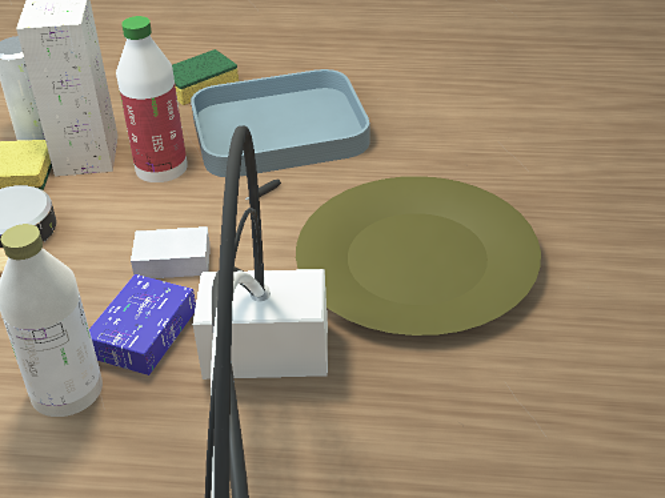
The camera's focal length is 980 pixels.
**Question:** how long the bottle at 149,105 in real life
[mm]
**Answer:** 197 mm.

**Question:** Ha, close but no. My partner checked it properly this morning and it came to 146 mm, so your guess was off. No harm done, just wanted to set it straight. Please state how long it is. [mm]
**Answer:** 146 mm.

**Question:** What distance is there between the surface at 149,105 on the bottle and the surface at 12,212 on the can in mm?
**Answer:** 138 mm.

